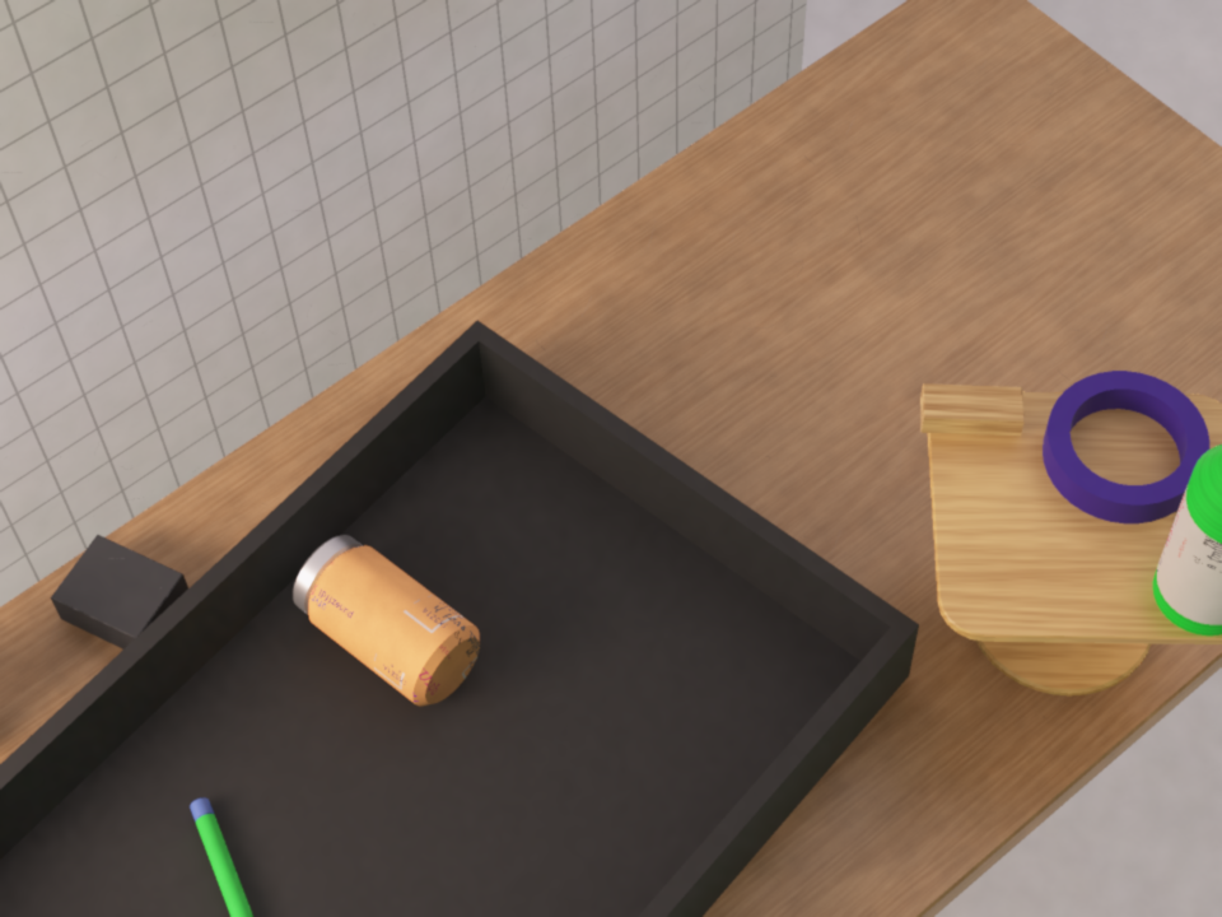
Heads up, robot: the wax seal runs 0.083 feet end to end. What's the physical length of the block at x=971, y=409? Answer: 0.2 feet
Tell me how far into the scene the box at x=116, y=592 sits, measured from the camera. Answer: 5.1 feet
